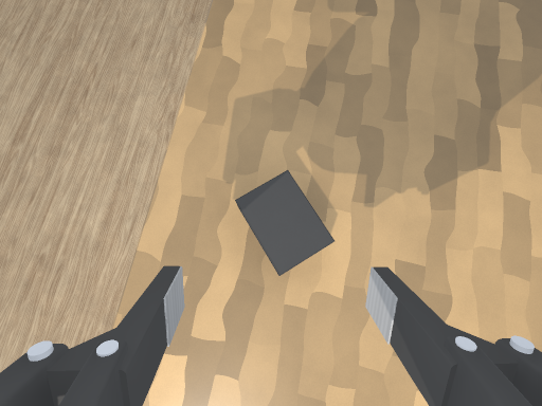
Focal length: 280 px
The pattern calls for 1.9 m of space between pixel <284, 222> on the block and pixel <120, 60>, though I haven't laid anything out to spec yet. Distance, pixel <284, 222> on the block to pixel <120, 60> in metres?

1.38 m

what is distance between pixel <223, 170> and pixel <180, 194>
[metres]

0.03 m

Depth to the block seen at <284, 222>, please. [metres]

0.17 m

